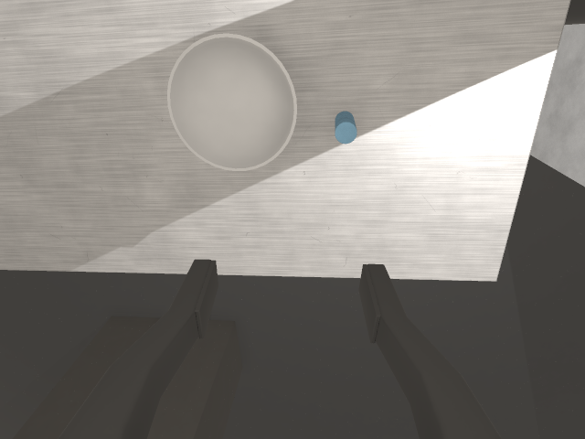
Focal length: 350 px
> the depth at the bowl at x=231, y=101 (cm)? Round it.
38 centimetres
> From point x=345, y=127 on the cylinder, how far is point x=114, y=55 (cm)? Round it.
26 centimetres
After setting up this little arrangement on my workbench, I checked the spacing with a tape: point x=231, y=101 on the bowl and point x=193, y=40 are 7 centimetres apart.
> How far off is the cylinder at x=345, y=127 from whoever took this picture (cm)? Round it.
33 centimetres
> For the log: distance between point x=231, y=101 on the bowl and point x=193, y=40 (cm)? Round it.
7 centimetres
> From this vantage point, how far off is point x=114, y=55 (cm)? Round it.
37 centimetres
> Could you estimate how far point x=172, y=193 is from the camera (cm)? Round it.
44 centimetres
